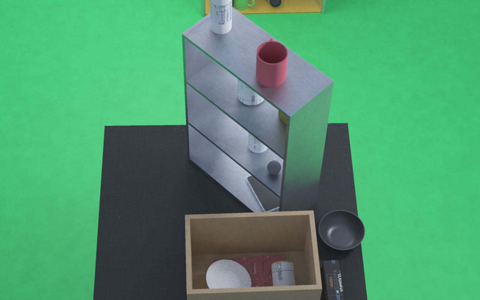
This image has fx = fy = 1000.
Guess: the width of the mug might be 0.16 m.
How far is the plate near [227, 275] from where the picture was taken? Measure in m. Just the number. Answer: 3.03
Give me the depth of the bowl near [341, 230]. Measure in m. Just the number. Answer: 3.17
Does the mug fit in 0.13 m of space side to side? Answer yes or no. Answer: yes
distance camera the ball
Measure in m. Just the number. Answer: 3.01
